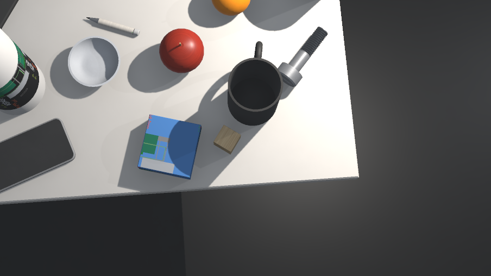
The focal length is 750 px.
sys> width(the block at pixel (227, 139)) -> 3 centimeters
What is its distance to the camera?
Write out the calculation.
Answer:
Physical span = 3.0 cm (from the question)
Endpoints: (218, 134), (236, 144)
Span in pixels = √((236 - 218)² + (144 - 134)²) = 21 px
Distance from the camera = focal length × physical span / span in pixels = 750 × 3.0 / 21 = 107.1 cm
